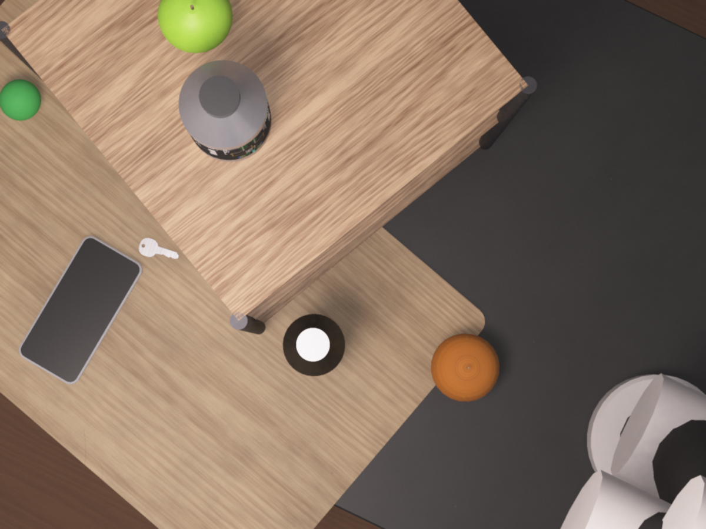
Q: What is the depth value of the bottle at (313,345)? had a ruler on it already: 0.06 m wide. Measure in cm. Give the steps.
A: Actual span: about 6.0 cm (your figure)
Edges: (283, 345), (345, 345)
Apparent span = 345 - 283 = 62 px
Focal length: about 1710 px
Depth = focal length * actual span / apparent span = 1710 * 6.0 / 62 = 165.5 cm
